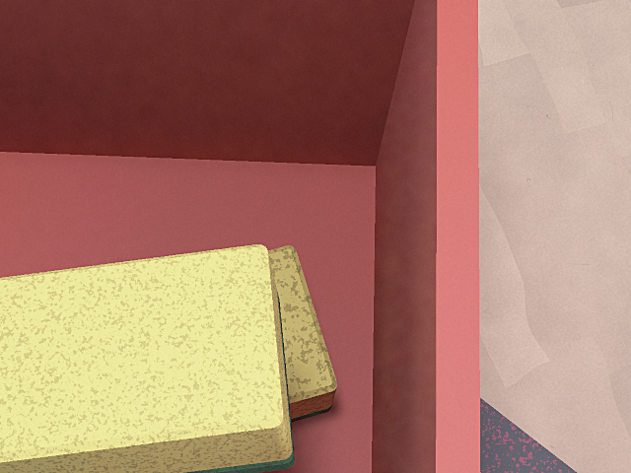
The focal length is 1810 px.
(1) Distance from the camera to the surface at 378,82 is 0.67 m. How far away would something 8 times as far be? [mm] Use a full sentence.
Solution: That comes to 5360 mm.
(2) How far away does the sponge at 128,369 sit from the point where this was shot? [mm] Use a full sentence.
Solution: The camera sees the sponge at 128,369 at a depth of 532 mm.
